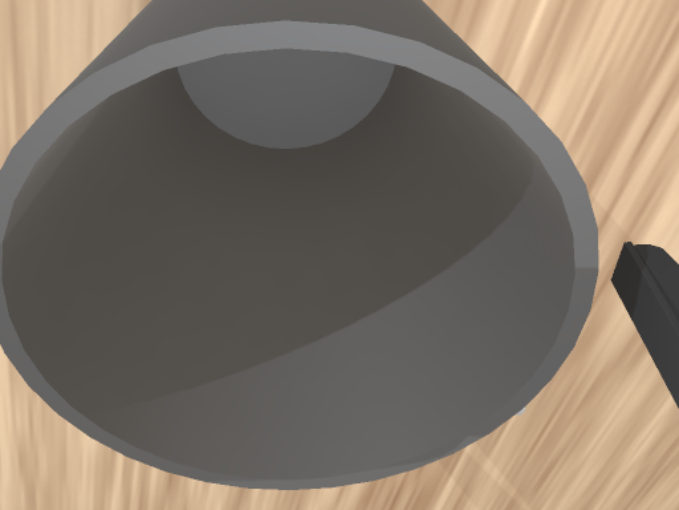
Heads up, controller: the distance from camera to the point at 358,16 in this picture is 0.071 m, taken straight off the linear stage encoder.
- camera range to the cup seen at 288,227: 0.147 m
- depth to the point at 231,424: 0.115 m
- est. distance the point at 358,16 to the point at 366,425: 0.067 m
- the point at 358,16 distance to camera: 0.071 m
